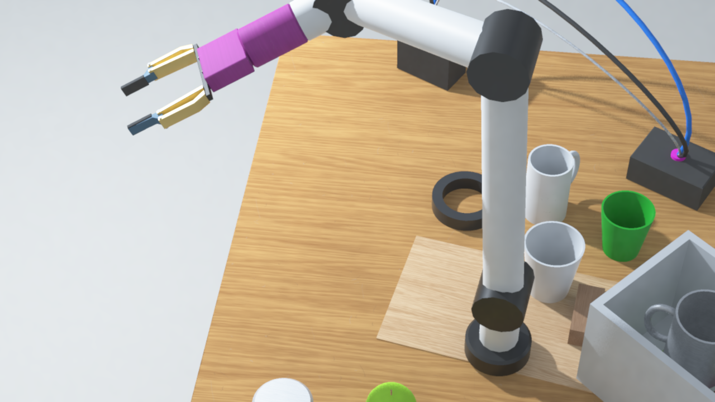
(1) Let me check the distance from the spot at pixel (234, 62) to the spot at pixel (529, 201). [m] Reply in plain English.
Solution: roughly 0.58 m
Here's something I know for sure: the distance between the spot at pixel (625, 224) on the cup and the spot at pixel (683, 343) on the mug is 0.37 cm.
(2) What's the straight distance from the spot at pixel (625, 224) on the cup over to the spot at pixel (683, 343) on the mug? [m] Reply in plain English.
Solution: I think there's been a mix-up: it looks like 0.37 m, not 0.37 cm.
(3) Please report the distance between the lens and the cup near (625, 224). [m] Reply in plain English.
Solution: The depth is 2 m.
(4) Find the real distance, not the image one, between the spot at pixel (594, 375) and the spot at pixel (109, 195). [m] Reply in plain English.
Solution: The distance is about 1.82 m.
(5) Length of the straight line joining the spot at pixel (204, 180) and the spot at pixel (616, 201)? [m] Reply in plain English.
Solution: Roughly 1.58 m in a straight line.
